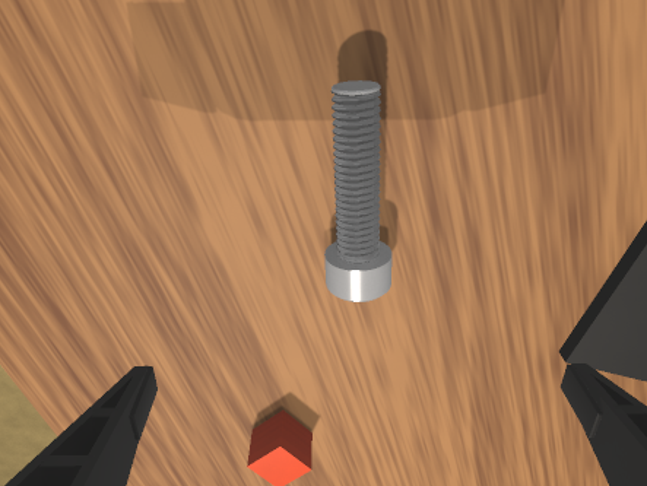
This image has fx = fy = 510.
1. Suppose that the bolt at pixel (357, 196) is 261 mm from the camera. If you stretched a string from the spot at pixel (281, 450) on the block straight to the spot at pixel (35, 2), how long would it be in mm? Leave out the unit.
299
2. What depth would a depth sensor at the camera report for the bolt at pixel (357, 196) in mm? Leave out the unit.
261
